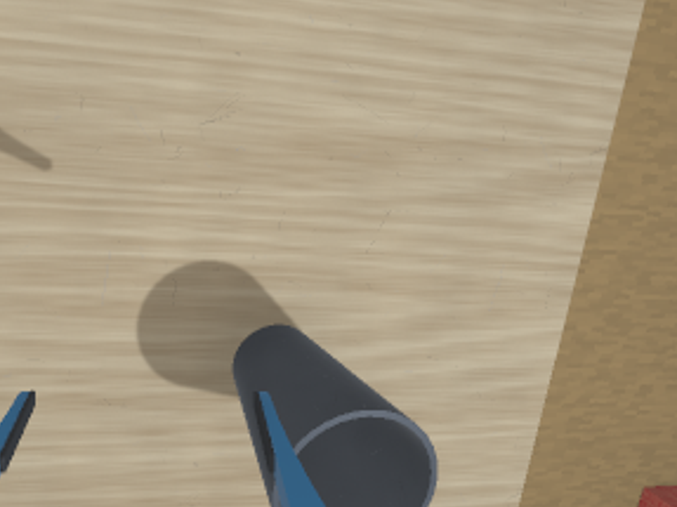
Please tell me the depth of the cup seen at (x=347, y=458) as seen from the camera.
28.7 cm
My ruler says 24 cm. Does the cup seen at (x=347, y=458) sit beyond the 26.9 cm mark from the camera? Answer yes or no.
no
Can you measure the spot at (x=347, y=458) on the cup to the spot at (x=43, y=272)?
15 cm
